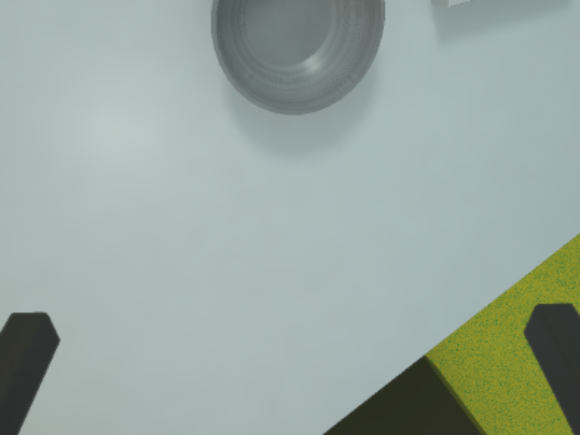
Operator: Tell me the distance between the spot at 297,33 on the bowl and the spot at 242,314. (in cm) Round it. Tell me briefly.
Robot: About 25 centimeters.
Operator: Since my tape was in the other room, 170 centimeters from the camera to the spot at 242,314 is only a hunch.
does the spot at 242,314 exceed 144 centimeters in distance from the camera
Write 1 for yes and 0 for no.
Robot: 0
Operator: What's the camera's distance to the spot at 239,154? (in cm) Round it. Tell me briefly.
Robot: Looks like 37 centimeters.
